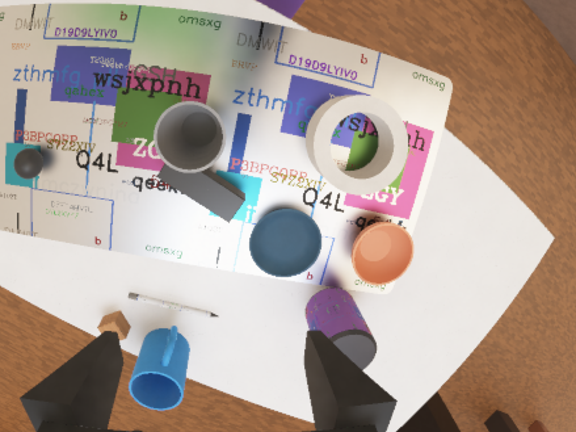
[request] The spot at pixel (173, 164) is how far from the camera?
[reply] approx. 33.7 centimetres
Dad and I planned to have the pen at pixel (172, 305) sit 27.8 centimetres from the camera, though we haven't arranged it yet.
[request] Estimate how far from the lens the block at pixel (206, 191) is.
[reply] approx. 41.2 centimetres
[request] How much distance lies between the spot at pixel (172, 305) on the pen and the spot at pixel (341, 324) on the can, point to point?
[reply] approx. 23 centimetres
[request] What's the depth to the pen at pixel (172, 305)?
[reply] approx. 48 centimetres
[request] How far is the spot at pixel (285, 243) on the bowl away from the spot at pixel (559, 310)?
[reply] approx. 218.6 centimetres
